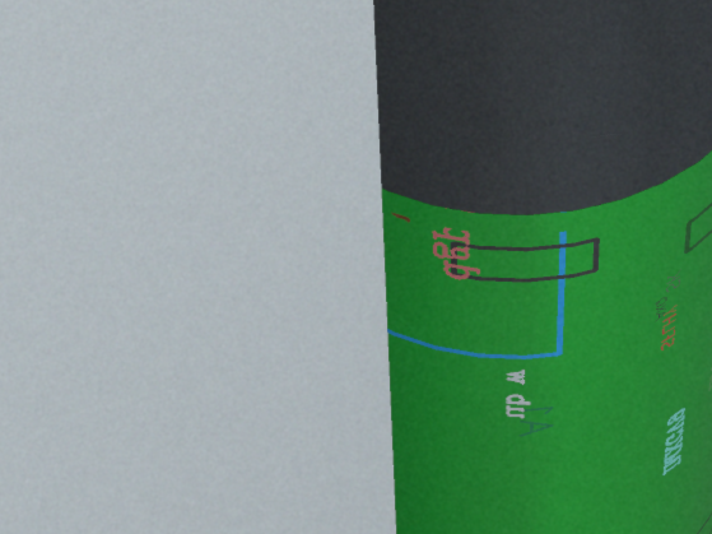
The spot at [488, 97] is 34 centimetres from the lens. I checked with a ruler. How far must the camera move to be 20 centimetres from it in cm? 14 centimetres
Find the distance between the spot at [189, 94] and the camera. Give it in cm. 28.1 centimetres
